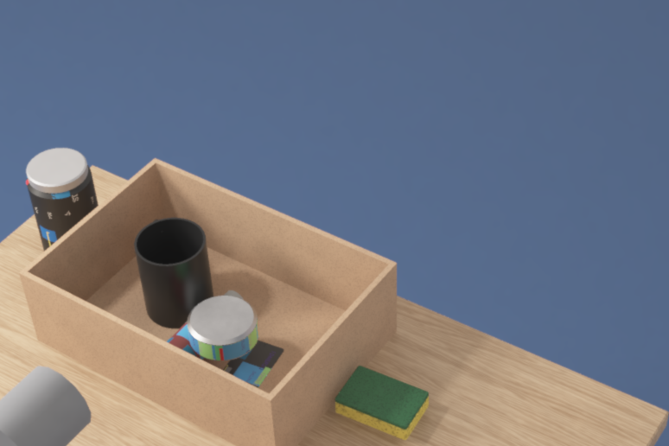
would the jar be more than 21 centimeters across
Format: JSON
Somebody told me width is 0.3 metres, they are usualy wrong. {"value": false}
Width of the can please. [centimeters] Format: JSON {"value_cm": 8}
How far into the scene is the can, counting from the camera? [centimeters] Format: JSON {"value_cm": 159}
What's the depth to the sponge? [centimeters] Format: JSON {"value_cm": 157}
